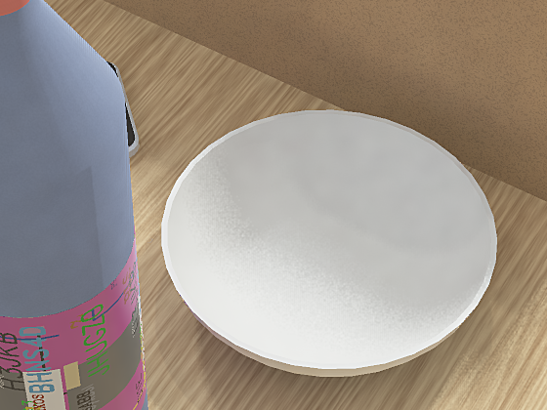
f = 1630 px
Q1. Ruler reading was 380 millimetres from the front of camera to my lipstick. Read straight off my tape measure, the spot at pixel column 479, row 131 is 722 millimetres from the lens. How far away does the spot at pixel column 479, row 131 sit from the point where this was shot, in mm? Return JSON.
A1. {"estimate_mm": 722}

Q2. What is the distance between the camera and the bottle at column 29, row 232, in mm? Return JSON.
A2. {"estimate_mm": 497}

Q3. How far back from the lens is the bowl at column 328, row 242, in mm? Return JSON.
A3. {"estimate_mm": 707}

